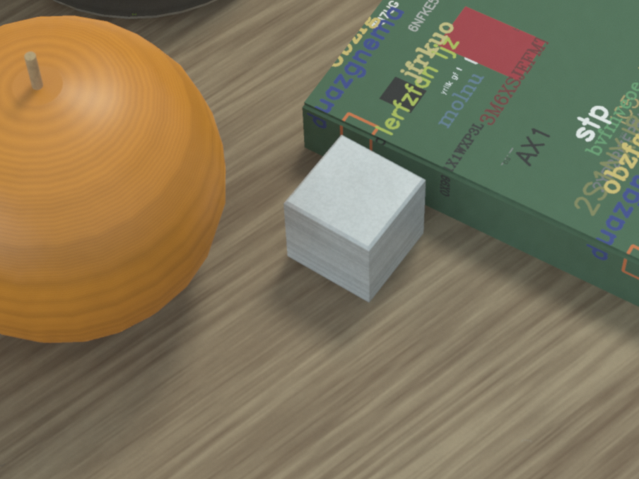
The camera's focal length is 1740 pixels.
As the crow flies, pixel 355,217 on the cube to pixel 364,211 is 0.3cm.
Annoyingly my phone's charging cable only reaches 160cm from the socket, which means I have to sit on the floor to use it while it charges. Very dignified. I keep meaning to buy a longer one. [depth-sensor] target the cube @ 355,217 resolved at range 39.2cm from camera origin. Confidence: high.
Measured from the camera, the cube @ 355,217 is 39.2cm away.
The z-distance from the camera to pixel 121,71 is 36.5cm.
